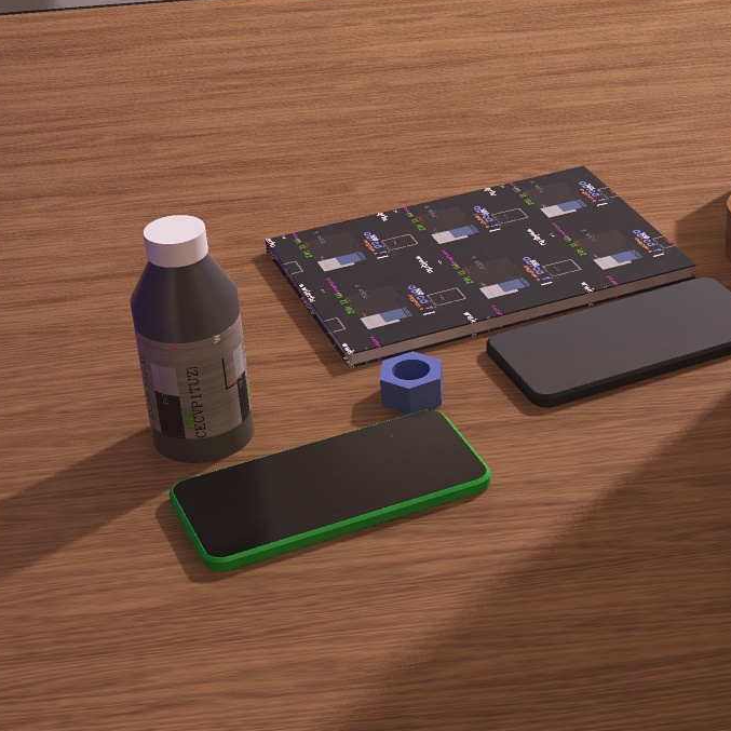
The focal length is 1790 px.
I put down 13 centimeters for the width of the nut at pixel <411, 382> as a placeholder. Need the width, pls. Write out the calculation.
Distance: about 94.5 cm
Endpoints: (380, 382), (442, 382)
Size in pixels = 442 - 380 = 62 px
True size = distance * size in pixels / focal length = 94.5 * 62 / 1790 = 3.3 cm
